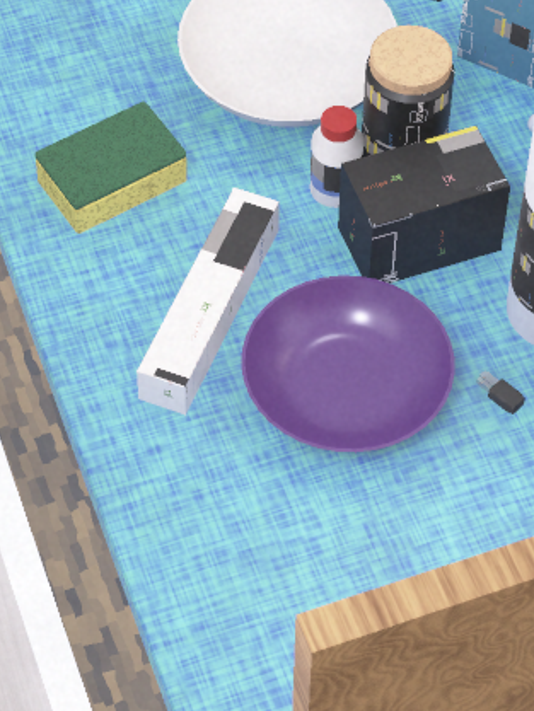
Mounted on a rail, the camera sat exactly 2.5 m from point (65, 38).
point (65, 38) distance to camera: 2.5 m
